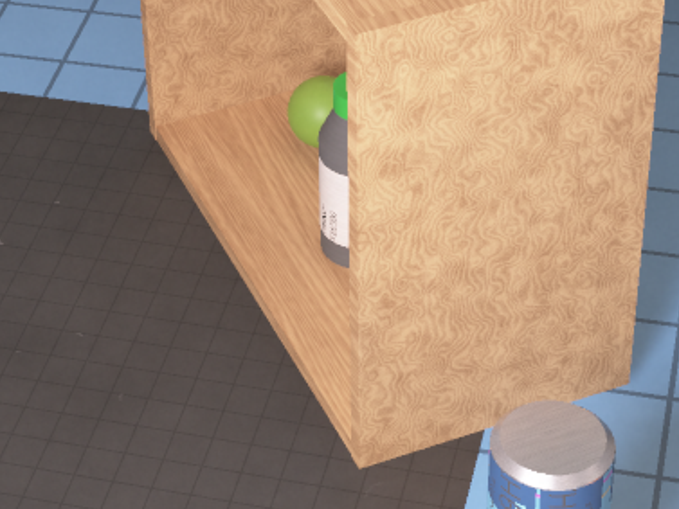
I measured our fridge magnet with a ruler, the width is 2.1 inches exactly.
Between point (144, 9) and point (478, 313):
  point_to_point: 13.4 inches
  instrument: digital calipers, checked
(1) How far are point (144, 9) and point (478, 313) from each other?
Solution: 13.4 inches
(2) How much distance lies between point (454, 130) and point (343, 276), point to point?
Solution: approx. 9.9 inches
